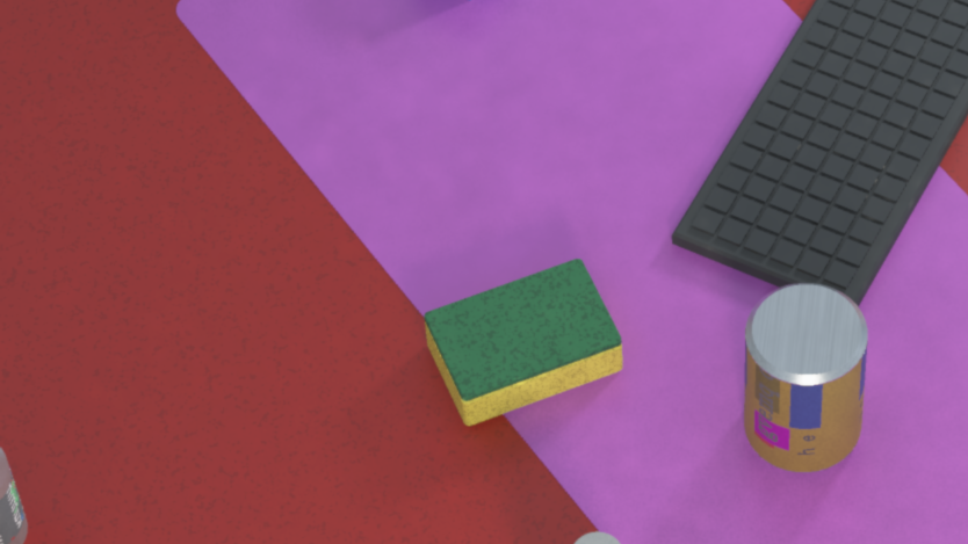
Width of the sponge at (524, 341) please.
About 8 centimetres.
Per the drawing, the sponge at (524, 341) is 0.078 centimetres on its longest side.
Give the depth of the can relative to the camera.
Its depth is about 209 centimetres.
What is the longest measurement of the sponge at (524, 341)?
Roughly 11 centimetres. The 0.078 centimetres figure must have the wrong number or unit.
